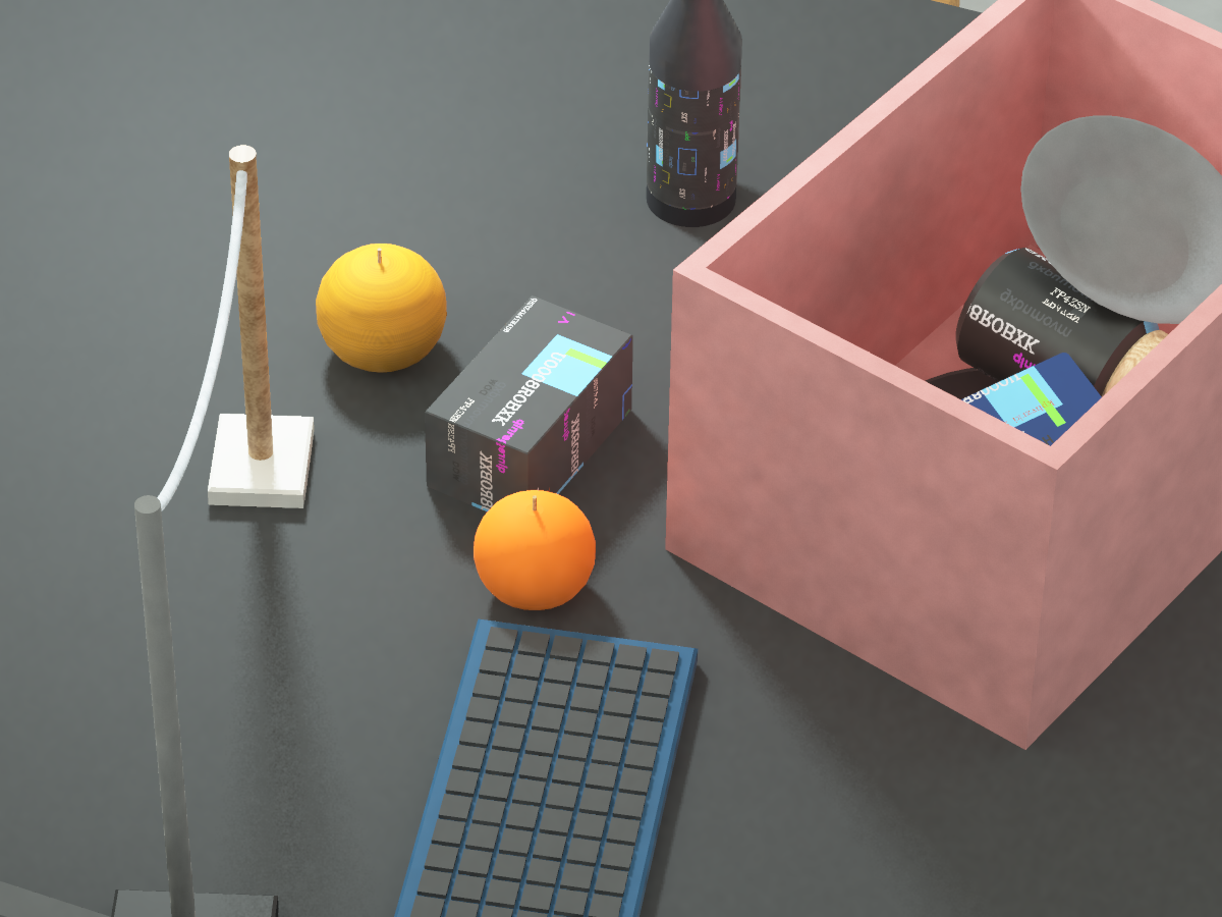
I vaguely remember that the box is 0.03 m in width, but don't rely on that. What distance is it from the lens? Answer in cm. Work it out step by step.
True size: about 9.3 cm
Opposite edges: (472, 360), (586, 460)
Size in pixels = sqrt((586 - 472)^2 + (460 - 360)^2) = 152 px
Focal length: about 4290 px
Depth = focal length * true size / size in pixels = 4290 * 9.3 / 152 = 262.5 cm
